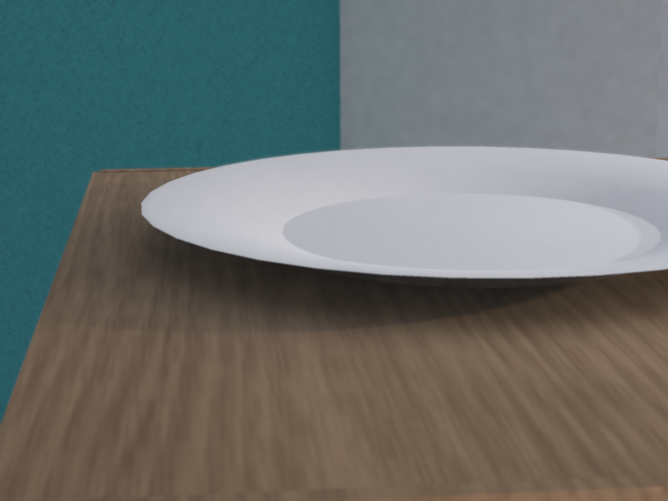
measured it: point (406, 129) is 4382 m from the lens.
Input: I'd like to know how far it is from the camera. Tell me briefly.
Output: I think there's been a mix-up: it looks like 4382 mm, not 4382 m.
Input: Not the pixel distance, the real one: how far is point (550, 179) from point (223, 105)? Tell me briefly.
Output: It's about 3617 mm.
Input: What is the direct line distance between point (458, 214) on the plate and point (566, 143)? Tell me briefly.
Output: ~3433 mm
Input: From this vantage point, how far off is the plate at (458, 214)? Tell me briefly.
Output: 604 mm from the camera.
